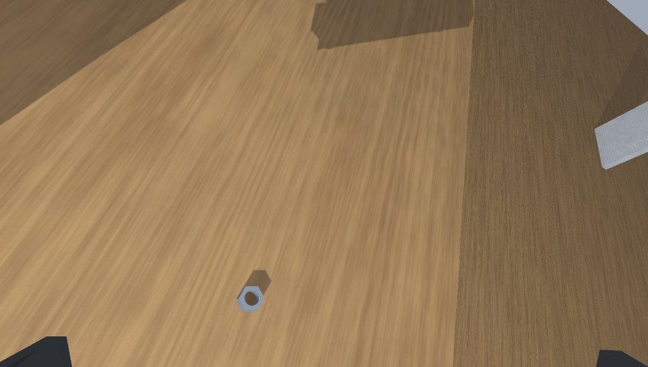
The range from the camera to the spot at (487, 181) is 175.6 centimetres.
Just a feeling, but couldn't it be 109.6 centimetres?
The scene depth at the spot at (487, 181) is 175.6 centimetres.
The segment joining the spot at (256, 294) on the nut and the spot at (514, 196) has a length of 180 centimetres.
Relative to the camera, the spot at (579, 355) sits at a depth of 154.8 centimetres.
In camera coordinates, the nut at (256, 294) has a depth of 27.5 centimetres.
